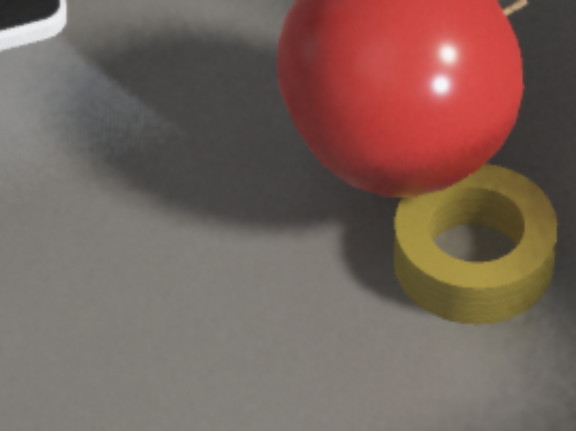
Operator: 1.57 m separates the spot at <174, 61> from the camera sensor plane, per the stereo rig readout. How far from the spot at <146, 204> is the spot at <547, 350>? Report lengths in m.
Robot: It comes to 0.16 m.
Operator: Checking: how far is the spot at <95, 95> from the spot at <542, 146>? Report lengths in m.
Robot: It comes to 0.17 m.
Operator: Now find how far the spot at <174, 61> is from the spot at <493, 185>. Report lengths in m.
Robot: It comes to 0.14 m.
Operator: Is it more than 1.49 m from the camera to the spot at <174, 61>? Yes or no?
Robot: yes
